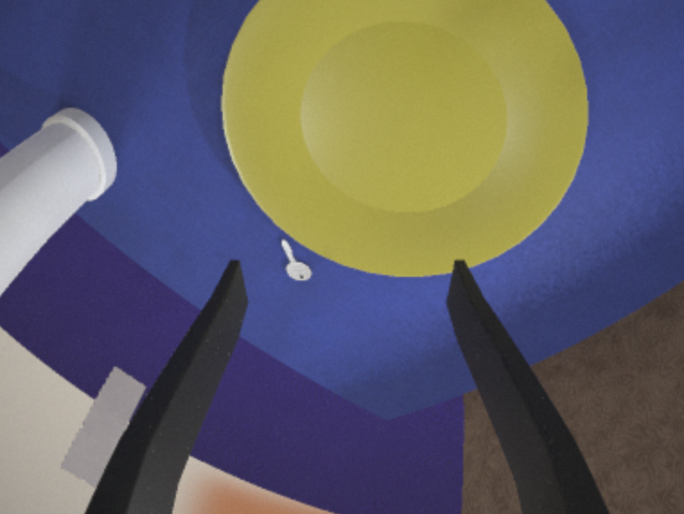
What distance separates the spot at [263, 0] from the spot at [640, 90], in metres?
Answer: About 0.248 m, straight-line.
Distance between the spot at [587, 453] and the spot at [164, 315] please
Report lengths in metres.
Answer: Approximately 1.973 m.
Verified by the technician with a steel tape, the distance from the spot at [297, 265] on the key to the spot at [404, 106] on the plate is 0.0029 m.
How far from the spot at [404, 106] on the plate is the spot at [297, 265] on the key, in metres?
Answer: It looks closer to 0.17 m, so I'd double-check that 0.0029 m.
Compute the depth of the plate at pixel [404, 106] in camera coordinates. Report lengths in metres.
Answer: 0.231 m or so.
